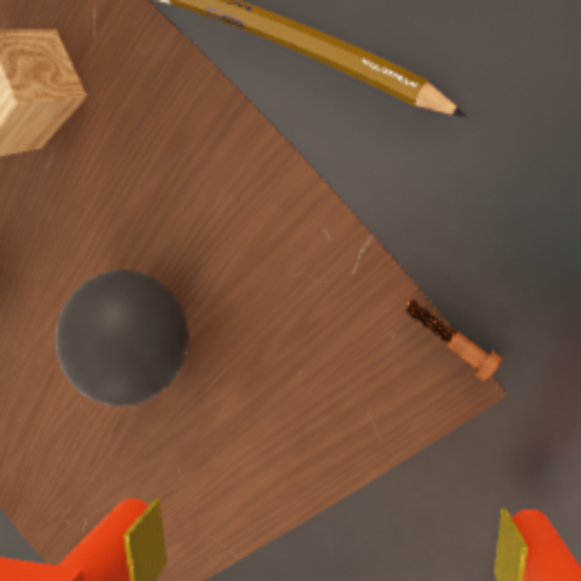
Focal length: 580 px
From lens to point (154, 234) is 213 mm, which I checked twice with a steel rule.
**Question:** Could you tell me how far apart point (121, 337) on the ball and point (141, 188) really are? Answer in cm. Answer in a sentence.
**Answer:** Point (121, 337) on the ball and point (141, 188) are 6.1 cm apart.

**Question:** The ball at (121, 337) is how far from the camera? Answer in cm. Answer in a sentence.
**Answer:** The distance between the lens and the ball at (121, 337) is 17.8 cm.

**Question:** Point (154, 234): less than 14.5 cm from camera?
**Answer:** no

